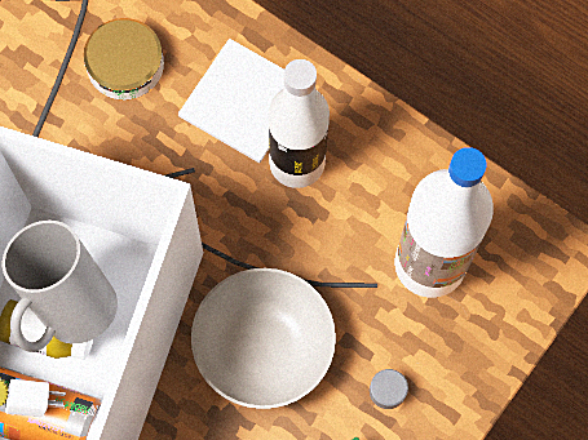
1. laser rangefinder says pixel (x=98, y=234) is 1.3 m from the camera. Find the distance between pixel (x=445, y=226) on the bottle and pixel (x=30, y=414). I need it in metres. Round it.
0.4
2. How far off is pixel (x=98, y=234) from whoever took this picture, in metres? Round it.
1.3
